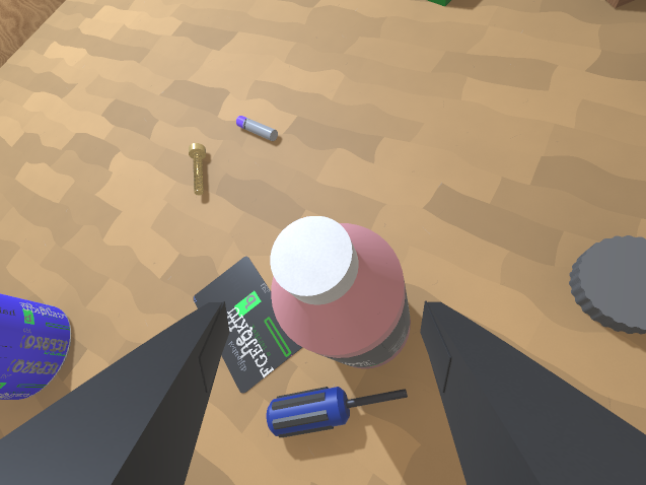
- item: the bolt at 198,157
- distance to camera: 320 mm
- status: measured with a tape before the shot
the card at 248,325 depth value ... 253 mm.
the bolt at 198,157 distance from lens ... 320 mm.
